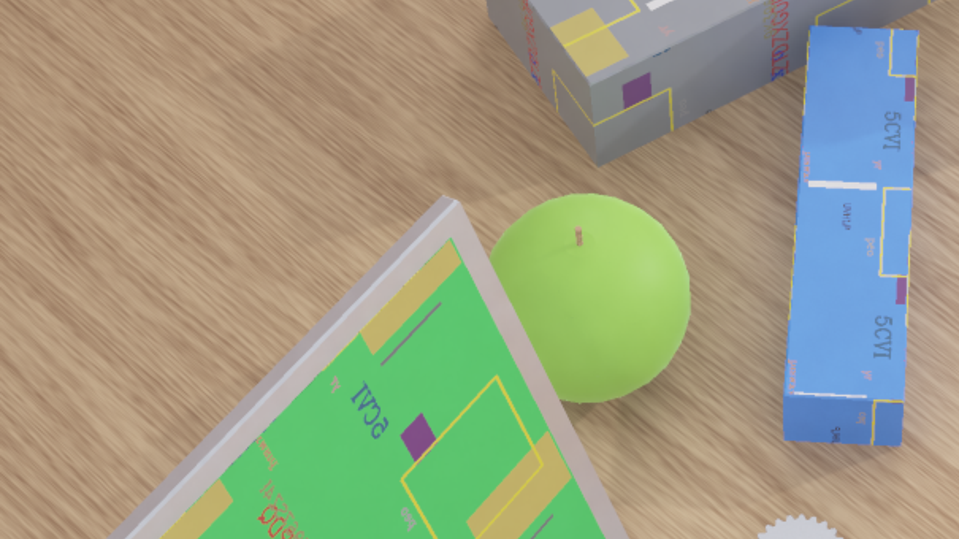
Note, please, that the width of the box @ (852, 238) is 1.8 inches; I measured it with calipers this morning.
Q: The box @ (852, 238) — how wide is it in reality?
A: Based on your figure, 1.8 inches.
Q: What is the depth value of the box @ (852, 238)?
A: The camera is 42.9 inches from the box @ (852, 238).
